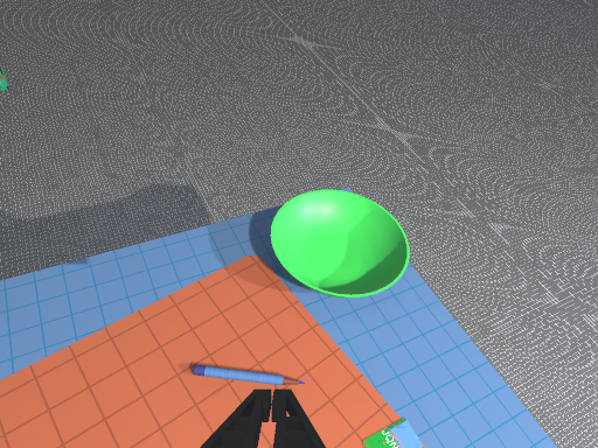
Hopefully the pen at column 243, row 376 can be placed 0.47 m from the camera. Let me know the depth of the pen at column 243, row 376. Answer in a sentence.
Seen from the camera, the pen at column 243, row 376 lies at a depth of 0.449 m.
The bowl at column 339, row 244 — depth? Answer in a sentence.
The camera sees the bowl at column 339, row 244 at a depth of 0.596 m.
